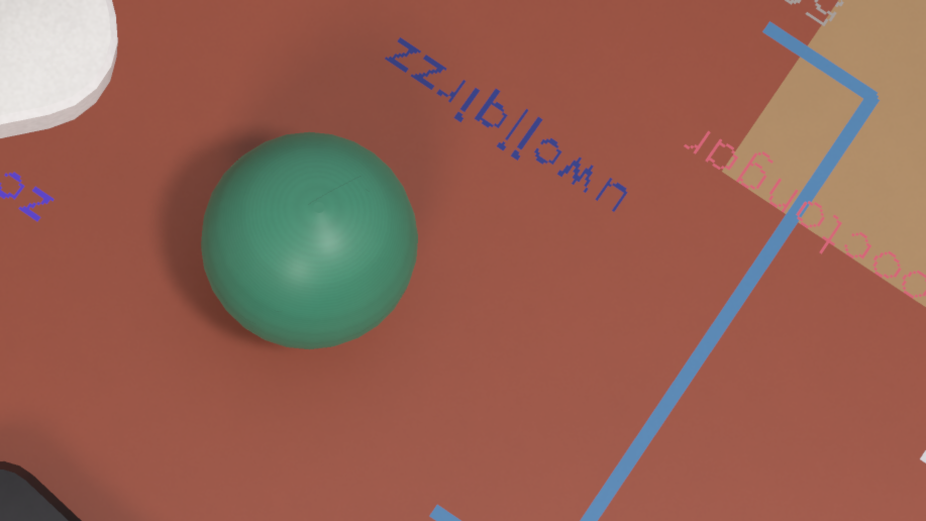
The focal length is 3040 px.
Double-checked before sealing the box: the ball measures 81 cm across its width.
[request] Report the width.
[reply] Roughly 3.9 cm. The 81 cm figure must have the wrong number or unit.
